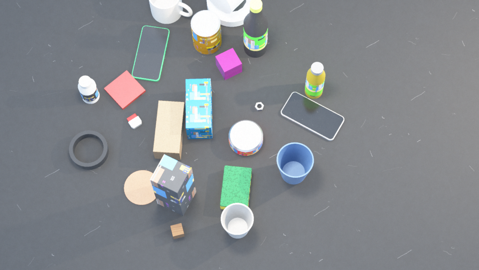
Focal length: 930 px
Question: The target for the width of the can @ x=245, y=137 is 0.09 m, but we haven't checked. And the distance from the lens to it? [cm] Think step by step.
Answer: True span ≈ 8.4 cm
Endpoints: (228, 138), (262, 138)
Apparent span = 262 - 228 = 34 px
Depth = focal length × true span / apparent span = 930 × 8.4 / 34 = 229.8 cm
